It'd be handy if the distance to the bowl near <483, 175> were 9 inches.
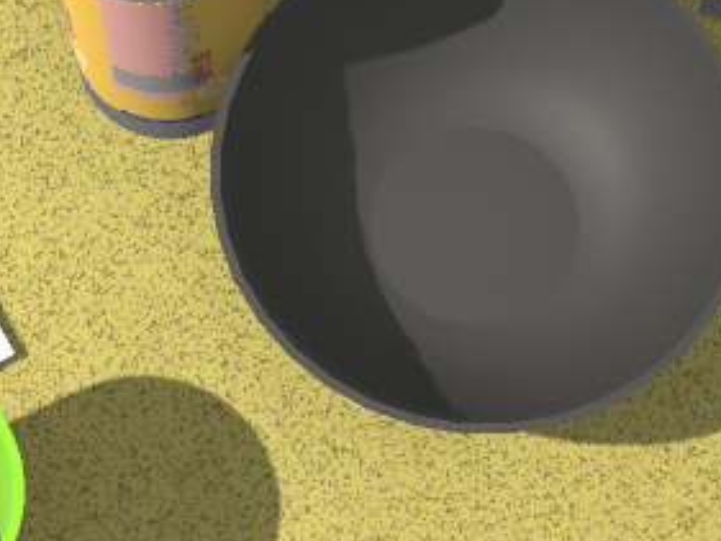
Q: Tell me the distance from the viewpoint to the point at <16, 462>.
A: Depth: 32 inches.
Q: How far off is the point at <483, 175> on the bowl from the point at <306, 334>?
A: It's about 3 inches.
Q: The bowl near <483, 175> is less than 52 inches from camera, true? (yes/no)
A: Yes
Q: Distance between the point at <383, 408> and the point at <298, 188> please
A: It's about 4 inches.
